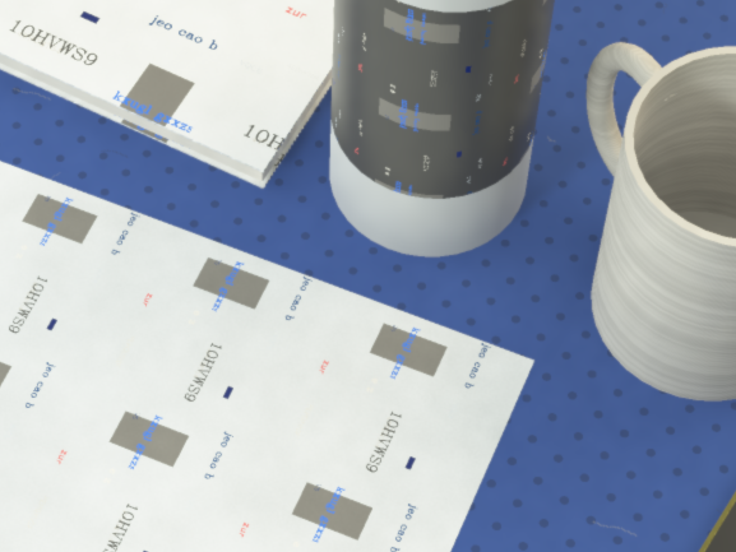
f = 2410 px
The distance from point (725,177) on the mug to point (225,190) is 18.9 cm.
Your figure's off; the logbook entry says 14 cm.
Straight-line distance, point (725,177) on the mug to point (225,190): 14 cm.
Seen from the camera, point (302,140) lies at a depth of 69.3 cm.
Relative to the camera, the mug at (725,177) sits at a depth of 66.5 cm.
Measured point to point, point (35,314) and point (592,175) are 16.3 cm apart.
